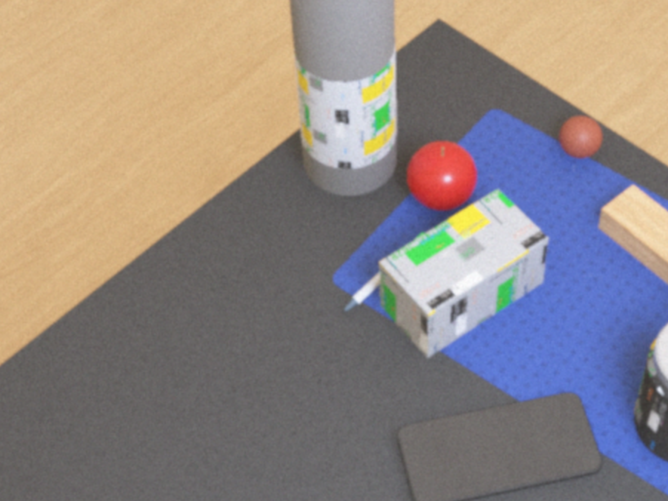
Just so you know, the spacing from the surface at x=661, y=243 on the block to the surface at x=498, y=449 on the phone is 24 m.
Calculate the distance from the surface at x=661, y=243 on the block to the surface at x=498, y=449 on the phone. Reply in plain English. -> That 24 m doesn't fit this picture. I'd estimate 24.5 centimetres.
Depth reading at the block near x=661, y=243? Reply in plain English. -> About 127.2 centimetres.
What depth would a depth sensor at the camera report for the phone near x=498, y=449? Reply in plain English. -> Close to 118.2 centimetres.
